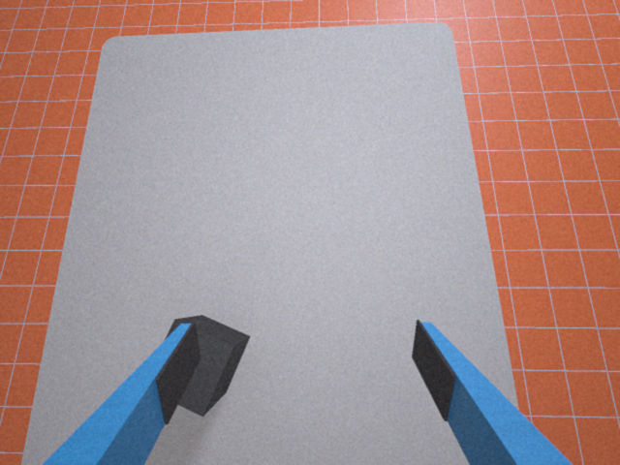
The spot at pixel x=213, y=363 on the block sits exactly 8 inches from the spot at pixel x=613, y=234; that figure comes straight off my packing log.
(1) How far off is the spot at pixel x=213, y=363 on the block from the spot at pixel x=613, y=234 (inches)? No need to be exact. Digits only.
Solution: 8
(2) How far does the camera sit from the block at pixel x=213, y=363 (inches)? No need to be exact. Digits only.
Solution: 4
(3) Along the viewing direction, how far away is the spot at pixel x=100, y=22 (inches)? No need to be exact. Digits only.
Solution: 7
